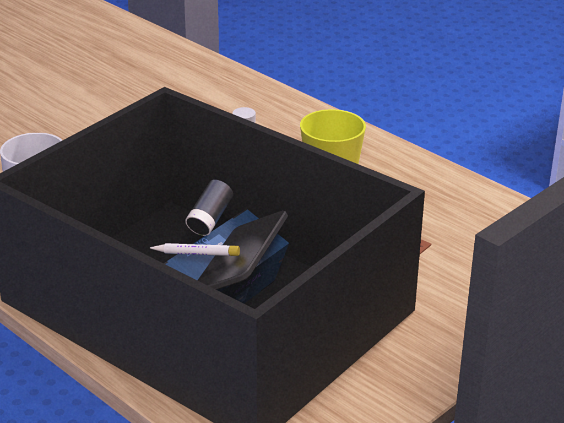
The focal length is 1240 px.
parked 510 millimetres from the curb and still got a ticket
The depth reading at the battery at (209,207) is 1448 millimetres.
